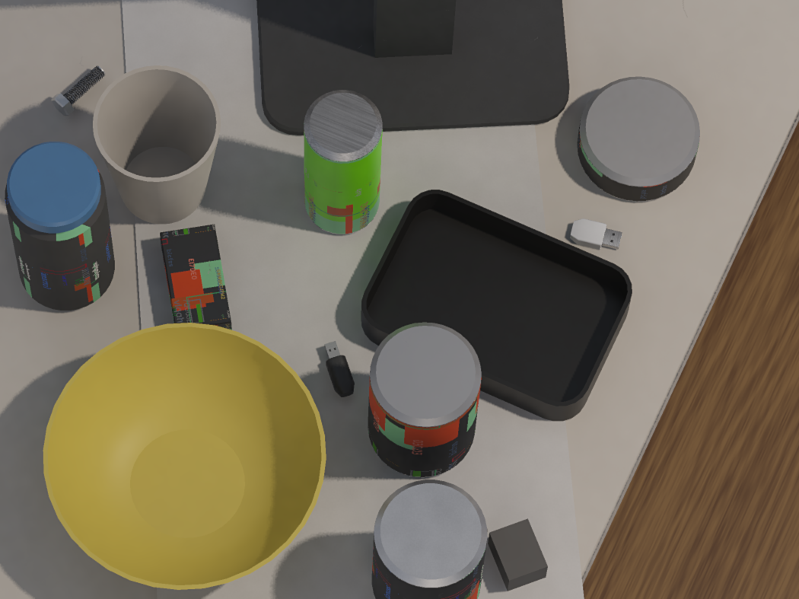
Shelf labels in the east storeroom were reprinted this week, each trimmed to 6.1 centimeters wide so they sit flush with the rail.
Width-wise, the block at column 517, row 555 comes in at 3 centimeters.
